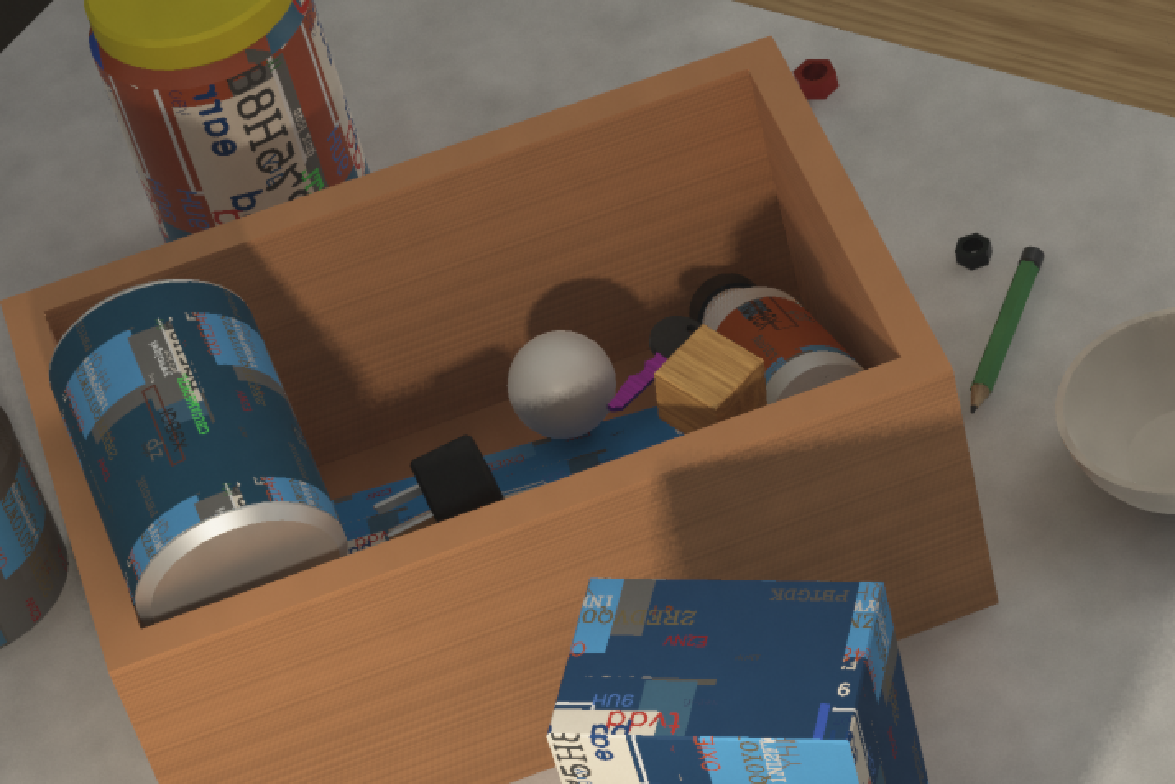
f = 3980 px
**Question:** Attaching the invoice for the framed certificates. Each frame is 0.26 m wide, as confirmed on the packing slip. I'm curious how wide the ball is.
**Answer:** 0.04 m

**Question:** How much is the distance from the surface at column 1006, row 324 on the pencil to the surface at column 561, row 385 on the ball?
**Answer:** 0.19 m

